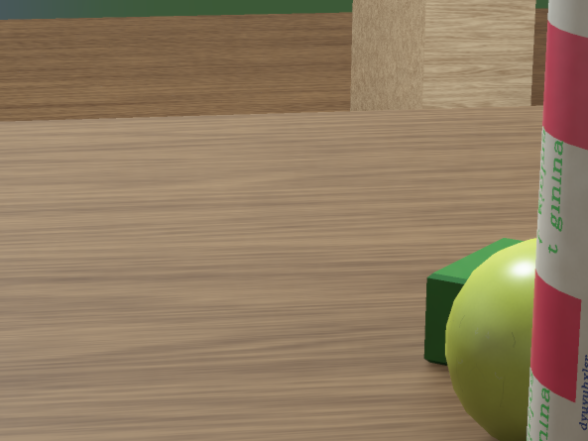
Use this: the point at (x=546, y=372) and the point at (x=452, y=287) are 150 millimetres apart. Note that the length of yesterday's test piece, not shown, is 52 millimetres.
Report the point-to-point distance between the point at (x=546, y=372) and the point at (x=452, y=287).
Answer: 150 millimetres.
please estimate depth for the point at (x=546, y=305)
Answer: 464 millimetres.
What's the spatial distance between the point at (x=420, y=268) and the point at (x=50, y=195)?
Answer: 164 millimetres.
